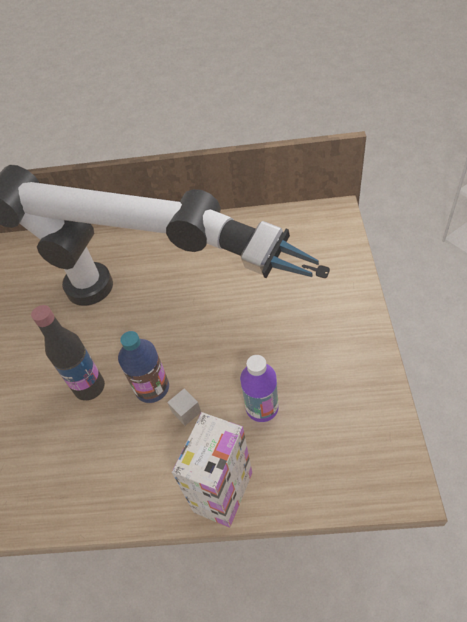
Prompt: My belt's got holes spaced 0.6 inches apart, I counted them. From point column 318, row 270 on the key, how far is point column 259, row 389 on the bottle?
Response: 8.8 inches

